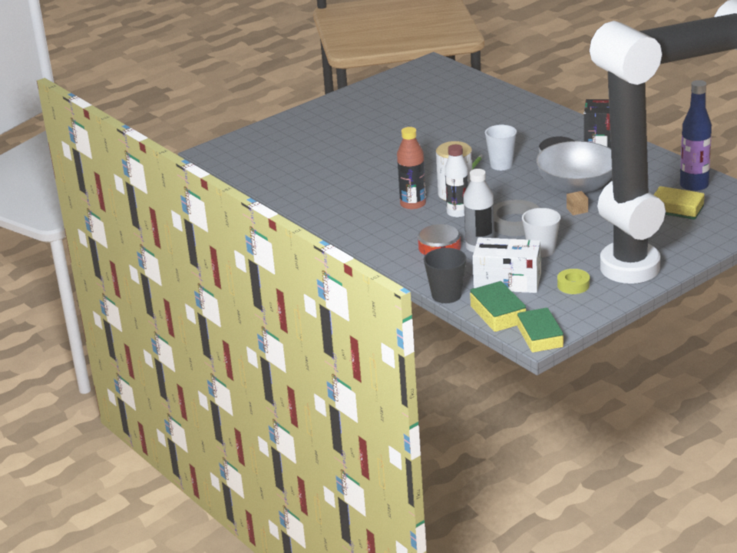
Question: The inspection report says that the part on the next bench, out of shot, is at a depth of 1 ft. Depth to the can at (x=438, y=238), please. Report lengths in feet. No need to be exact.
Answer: 10 ft

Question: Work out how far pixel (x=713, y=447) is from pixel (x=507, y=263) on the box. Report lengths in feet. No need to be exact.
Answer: 3 ft

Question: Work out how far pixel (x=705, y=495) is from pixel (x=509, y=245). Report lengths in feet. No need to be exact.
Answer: 3 ft

